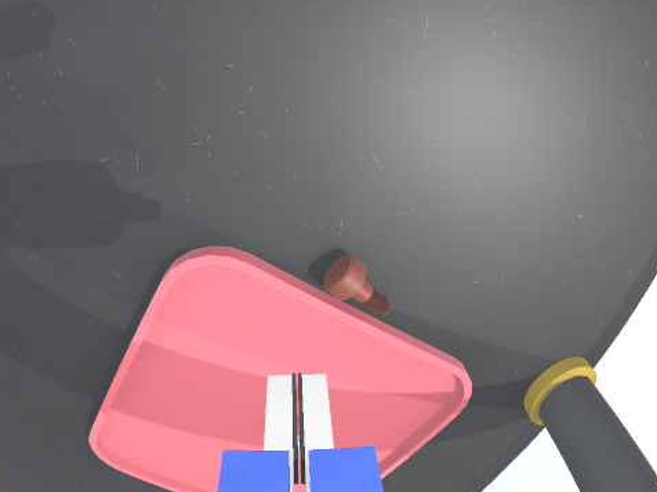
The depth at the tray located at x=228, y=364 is 13.5 inches.
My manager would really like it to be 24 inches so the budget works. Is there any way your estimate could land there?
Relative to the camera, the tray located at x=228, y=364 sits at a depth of 13.5 inches.
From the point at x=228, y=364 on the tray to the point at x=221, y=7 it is 10.9 inches.
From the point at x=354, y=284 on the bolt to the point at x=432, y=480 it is 13.6 inches.
